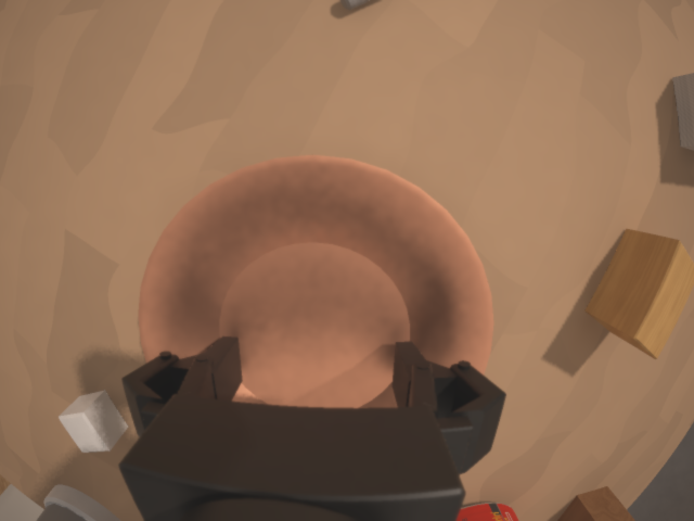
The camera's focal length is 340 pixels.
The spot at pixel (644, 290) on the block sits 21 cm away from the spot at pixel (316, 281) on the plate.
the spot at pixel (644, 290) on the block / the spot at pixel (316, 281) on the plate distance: 21 cm
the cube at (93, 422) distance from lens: 17.5 cm
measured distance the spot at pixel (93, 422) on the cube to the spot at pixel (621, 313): 36.9 cm
